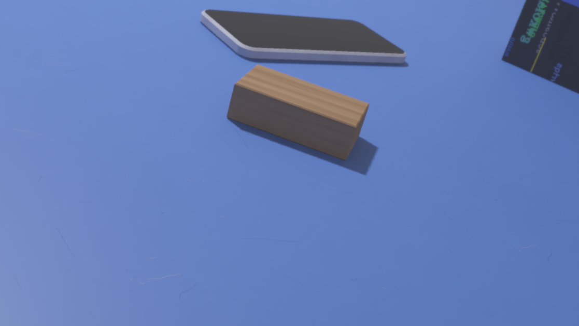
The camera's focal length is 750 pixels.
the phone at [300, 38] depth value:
20.9 in
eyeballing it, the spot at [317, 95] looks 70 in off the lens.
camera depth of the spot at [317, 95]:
16 in
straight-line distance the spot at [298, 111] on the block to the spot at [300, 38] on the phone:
6.1 in
